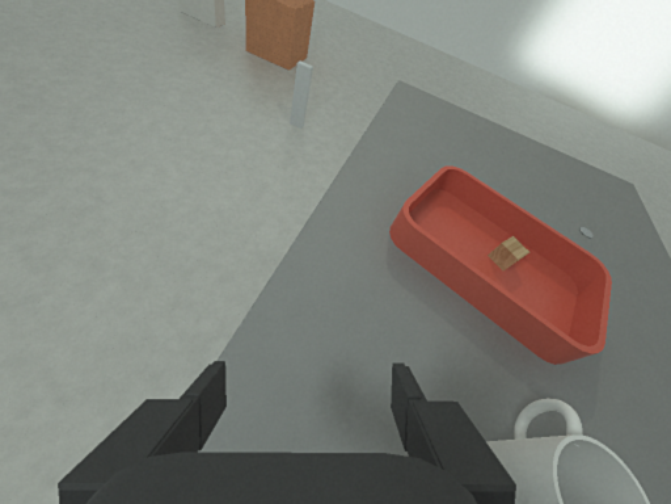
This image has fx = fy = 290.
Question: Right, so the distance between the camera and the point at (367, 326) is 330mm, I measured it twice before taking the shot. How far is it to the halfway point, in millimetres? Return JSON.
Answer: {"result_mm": 165}

